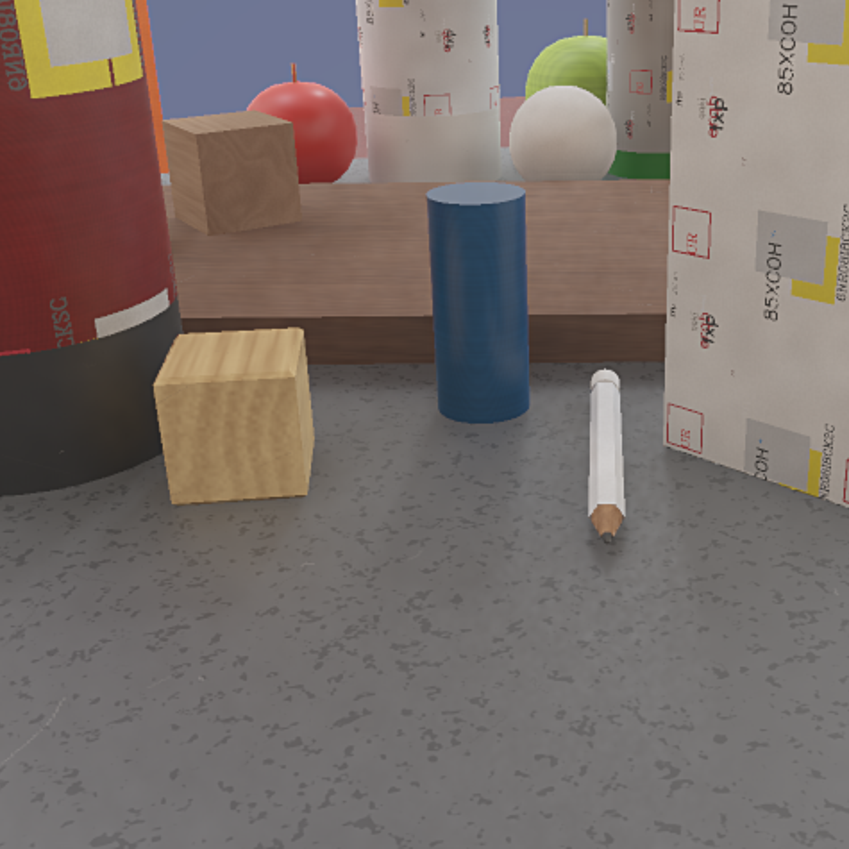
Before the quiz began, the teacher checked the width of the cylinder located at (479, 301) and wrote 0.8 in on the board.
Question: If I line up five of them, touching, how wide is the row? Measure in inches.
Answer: 4 in

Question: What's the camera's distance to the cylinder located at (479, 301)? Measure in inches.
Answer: 10.2 in

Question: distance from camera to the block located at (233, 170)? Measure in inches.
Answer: 14.7 in

